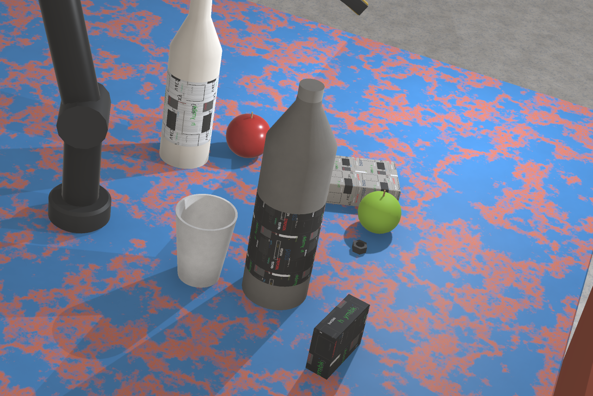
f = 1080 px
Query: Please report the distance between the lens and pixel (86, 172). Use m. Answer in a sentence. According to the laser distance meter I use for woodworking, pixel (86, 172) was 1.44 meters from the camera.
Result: The answer is 1.44 metres.
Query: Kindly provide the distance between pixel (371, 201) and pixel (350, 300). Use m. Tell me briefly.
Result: Straight line: 0.25 metres.
